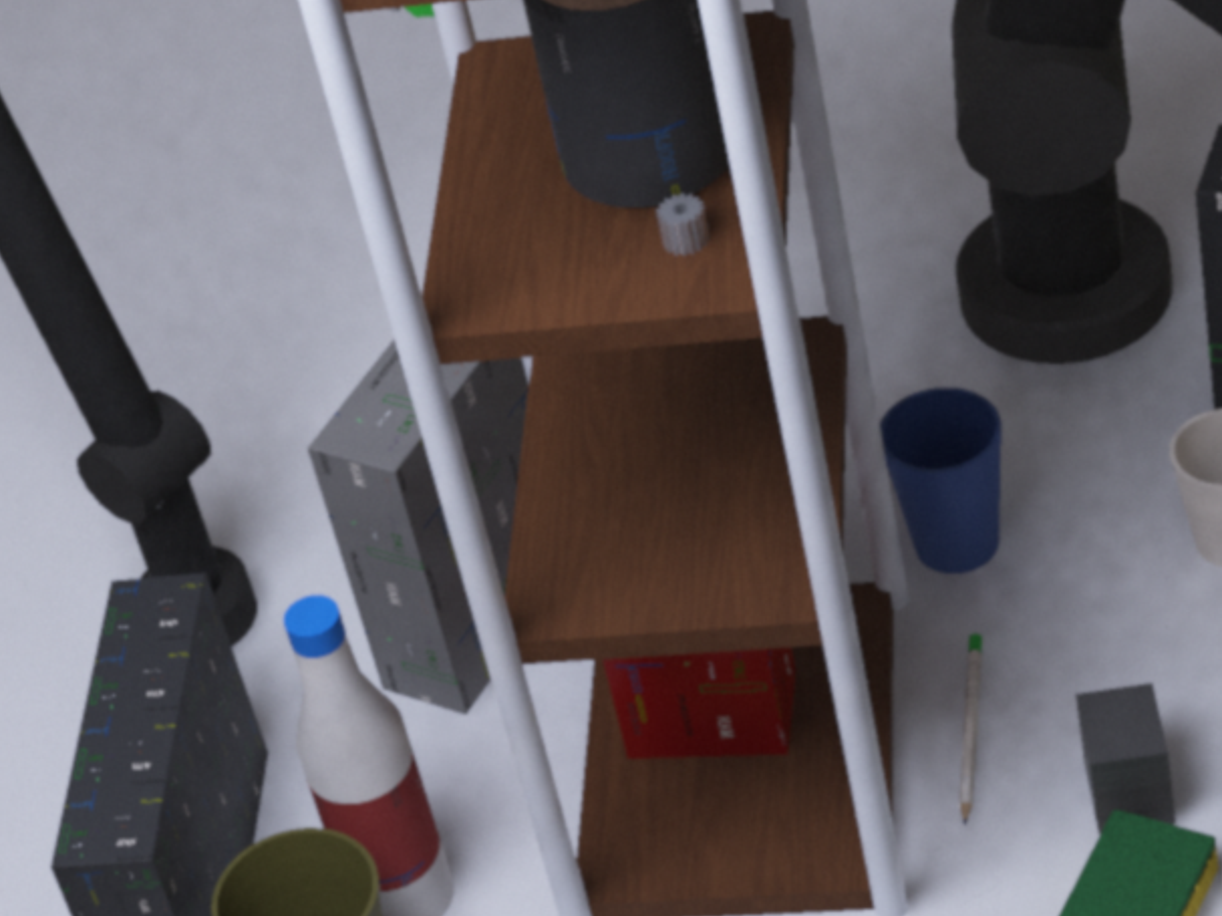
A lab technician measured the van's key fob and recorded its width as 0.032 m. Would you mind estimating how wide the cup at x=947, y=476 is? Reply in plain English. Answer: Around 0.06 m across.
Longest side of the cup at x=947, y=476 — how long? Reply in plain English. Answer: Roughly 0.11 m.
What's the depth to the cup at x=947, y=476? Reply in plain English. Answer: 2.08 m from the camera.
